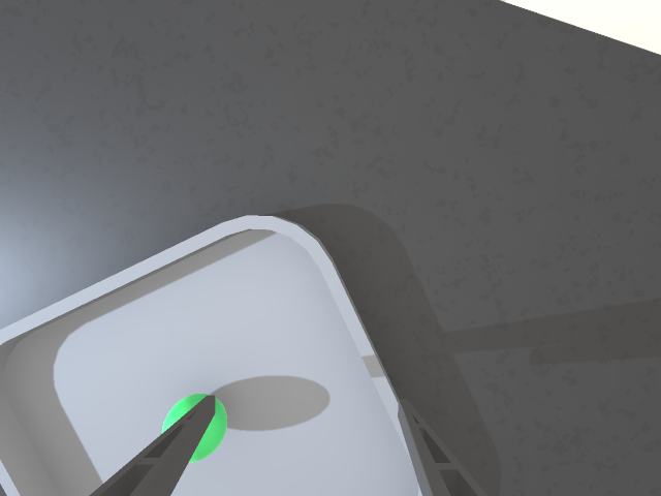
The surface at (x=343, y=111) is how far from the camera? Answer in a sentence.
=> In camera coordinates, the surface at (x=343, y=111) has a depth of 19 centimeters.
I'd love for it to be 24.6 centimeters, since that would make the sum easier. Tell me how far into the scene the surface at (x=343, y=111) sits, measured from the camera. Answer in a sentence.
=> Measured from the camera, the surface at (x=343, y=111) is 19 centimeters away.
